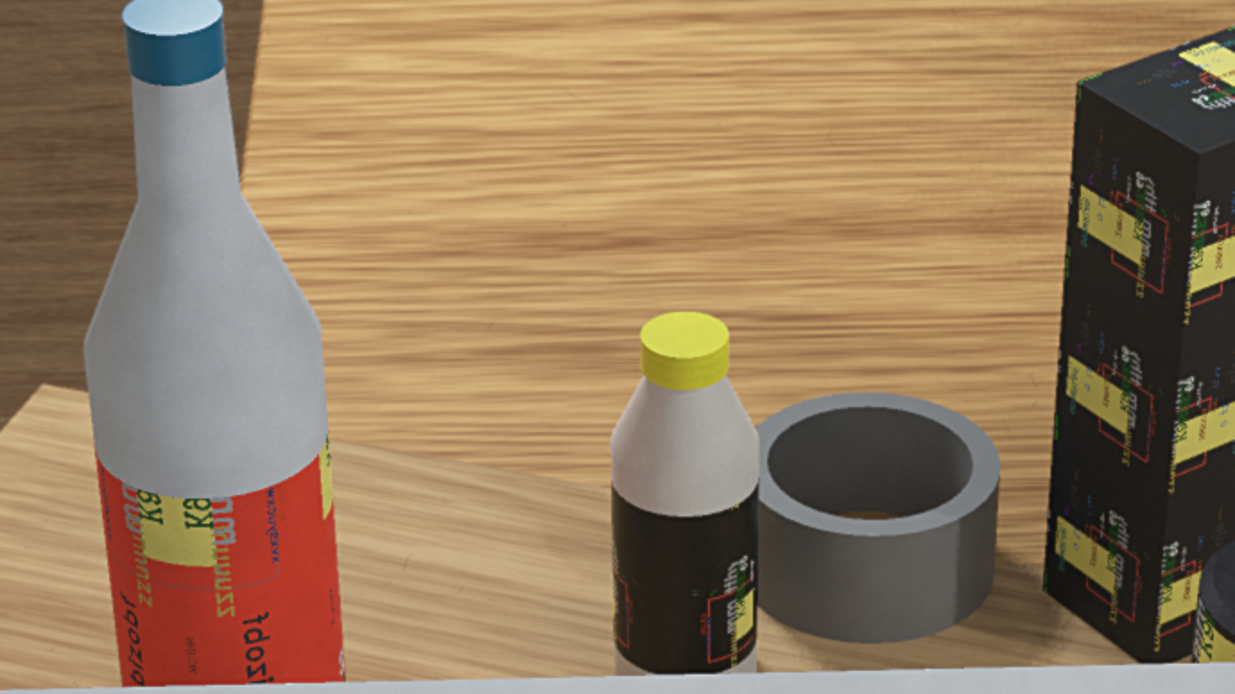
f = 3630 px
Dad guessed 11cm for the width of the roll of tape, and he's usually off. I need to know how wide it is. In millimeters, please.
I'd say 88 mm.
